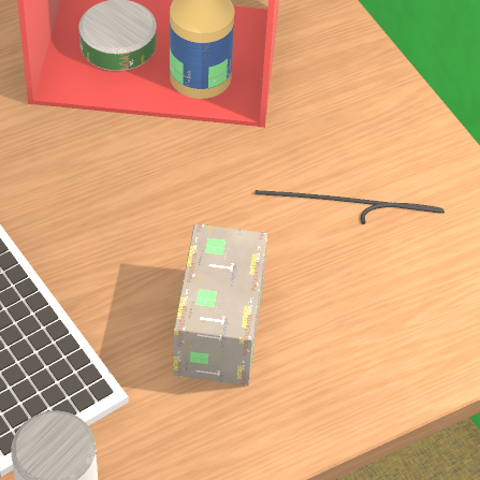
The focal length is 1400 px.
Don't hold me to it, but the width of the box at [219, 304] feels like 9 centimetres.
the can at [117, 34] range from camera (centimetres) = 152
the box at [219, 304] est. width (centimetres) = 7
